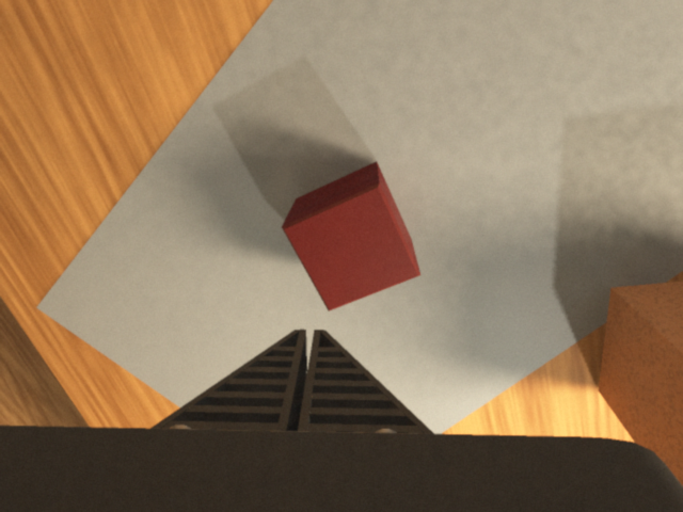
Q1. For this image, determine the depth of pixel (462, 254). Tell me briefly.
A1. Its depth is about 0.253 m.

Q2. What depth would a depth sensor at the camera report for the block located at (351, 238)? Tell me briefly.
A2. About 0.2 m from the camera.

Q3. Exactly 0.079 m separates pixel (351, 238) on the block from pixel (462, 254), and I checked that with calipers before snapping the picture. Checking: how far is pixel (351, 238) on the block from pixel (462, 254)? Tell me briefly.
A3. Straight line: 0.079 m.

